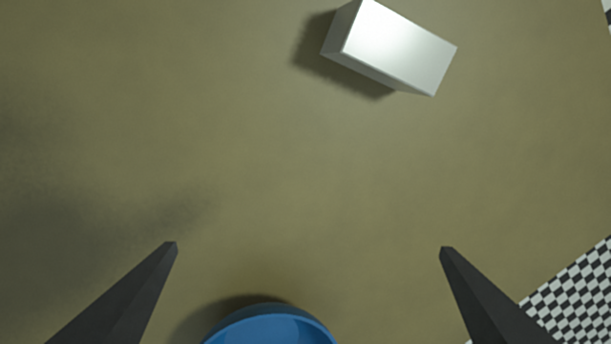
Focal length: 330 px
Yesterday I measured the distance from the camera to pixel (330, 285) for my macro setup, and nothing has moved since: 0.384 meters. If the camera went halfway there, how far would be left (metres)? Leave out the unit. 0.192
